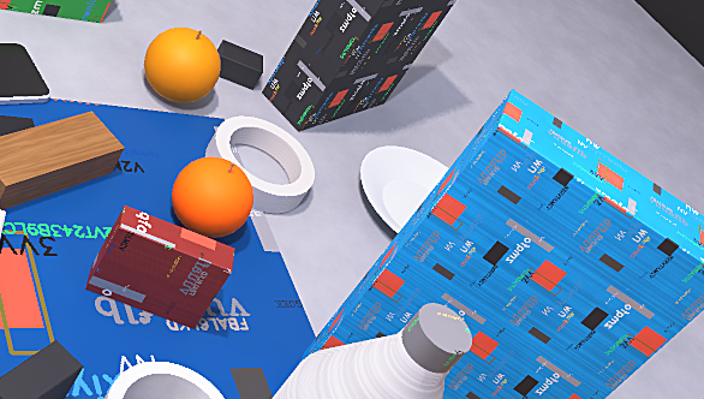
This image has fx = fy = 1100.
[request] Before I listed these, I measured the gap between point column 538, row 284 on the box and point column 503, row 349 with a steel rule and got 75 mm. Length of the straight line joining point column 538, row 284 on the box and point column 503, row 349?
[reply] 75 mm
